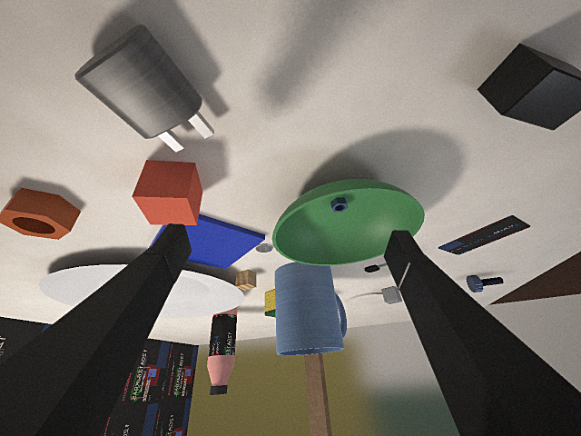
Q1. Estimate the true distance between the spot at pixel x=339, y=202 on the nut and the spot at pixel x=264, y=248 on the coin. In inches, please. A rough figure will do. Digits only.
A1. 5

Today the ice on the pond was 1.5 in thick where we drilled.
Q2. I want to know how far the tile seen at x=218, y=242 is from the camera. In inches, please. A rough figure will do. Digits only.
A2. 10

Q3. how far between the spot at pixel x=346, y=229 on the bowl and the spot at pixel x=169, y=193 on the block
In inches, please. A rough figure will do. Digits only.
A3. 7

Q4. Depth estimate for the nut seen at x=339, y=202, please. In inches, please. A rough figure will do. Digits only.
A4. 8

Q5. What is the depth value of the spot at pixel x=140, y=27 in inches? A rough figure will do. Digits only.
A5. 4

